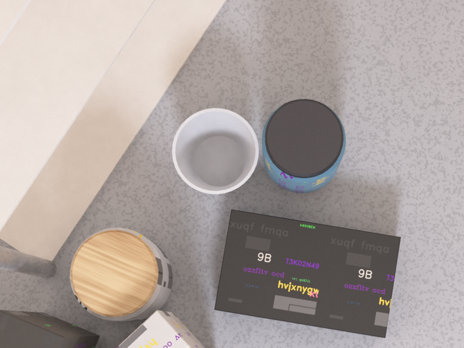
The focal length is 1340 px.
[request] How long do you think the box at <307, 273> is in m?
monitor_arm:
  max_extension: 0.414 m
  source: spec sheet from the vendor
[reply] 0.161 m
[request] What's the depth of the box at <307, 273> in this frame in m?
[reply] 1.256 m
